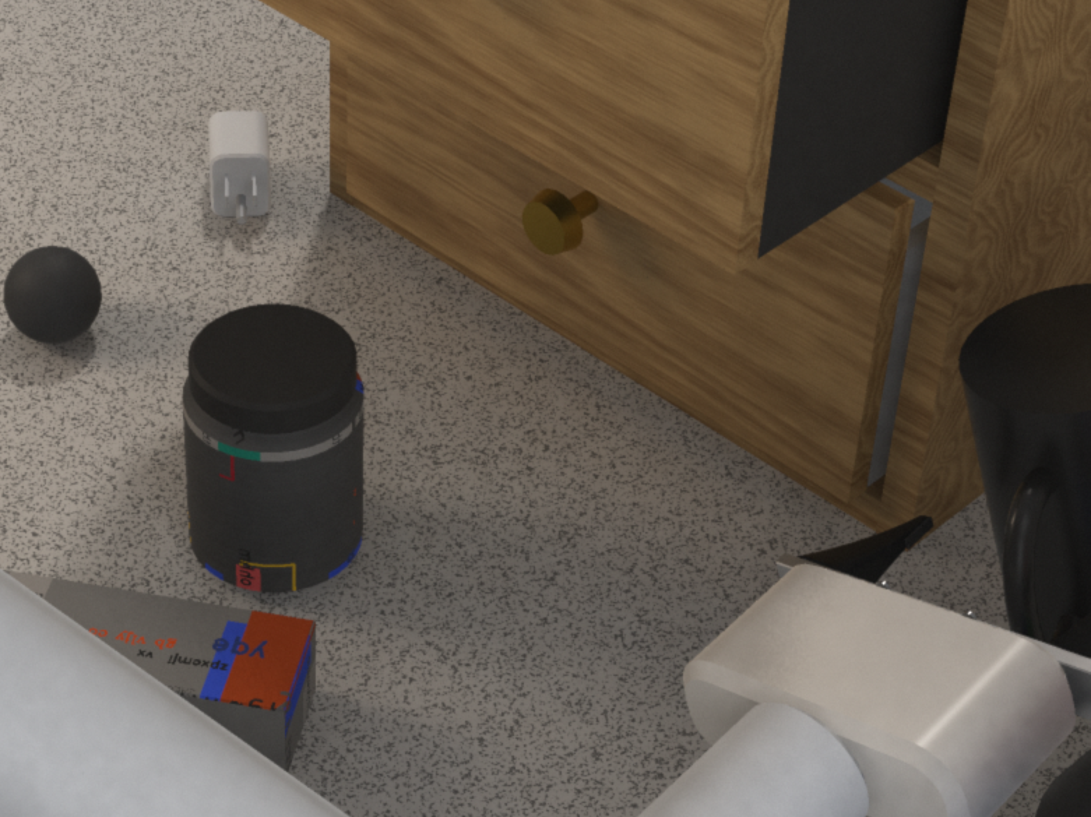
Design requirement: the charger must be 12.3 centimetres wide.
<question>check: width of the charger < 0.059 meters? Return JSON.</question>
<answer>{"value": true}</answer>
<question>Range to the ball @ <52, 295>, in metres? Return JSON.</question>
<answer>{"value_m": 1.146}</answer>
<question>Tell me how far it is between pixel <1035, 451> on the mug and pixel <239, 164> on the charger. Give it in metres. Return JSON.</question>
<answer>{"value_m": 0.473}</answer>
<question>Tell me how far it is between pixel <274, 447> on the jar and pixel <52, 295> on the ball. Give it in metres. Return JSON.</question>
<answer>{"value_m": 0.186}</answer>
